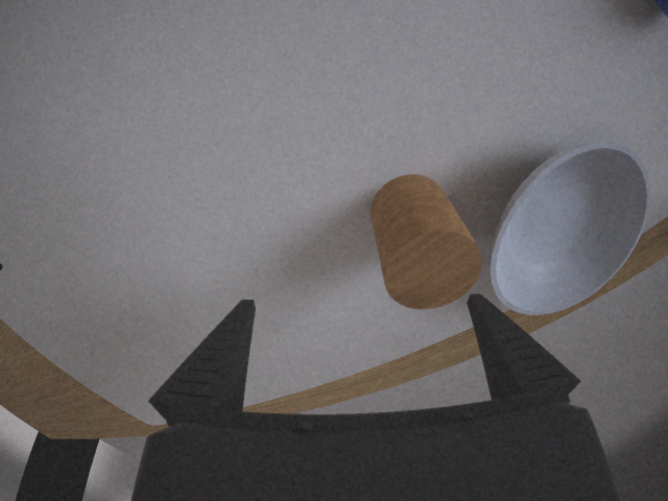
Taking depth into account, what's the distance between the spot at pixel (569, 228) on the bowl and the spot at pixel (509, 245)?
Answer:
Straight line: 1.7 in.
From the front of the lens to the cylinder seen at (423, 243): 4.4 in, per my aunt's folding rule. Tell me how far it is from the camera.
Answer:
Using the given value, 4.4 in.
